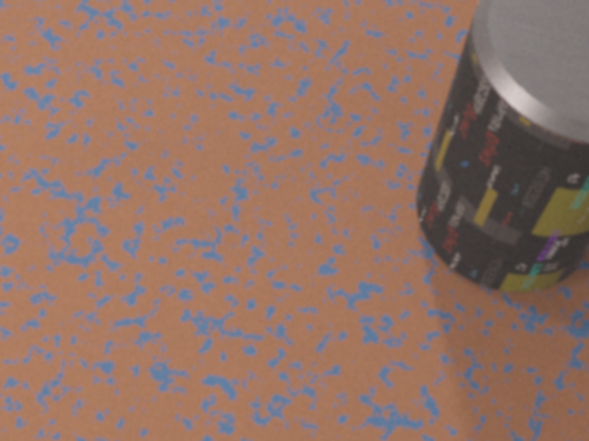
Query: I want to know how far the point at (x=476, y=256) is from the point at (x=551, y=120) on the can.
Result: 0.085 meters
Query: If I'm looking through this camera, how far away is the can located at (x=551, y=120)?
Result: 0.266 meters
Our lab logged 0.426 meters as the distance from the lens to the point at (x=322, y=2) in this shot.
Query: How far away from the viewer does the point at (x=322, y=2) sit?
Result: 0.426 meters
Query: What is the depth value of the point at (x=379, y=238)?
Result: 0.367 meters
